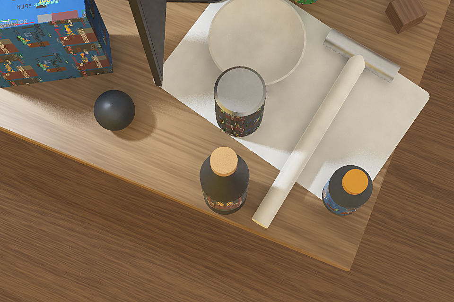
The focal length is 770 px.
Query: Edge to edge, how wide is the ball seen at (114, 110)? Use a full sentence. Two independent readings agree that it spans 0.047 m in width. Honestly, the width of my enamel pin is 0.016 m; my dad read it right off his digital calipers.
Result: The ball seen at (114, 110) measures 0.047 m across.
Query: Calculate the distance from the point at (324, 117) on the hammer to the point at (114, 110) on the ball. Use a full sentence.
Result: Measured point to point, the point at (324, 117) on the hammer and the point at (114, 110) on the ball are 0.243 m apart.
